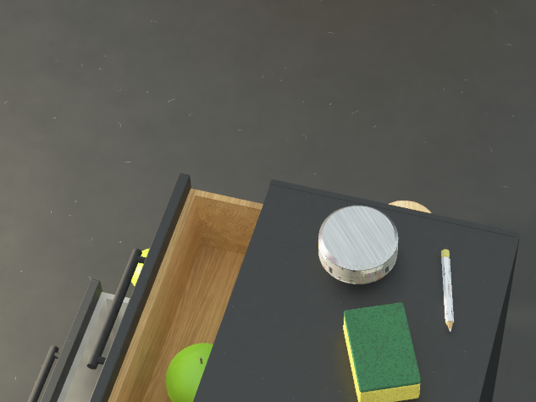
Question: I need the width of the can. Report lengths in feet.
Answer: 0.3

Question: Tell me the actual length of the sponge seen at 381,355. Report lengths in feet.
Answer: 0.3

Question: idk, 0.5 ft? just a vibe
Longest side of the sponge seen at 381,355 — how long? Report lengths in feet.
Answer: 0.3

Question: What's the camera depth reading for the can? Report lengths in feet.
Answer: 5.7

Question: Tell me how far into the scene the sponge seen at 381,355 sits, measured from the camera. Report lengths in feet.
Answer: 5.5

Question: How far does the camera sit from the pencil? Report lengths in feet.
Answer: 5.7

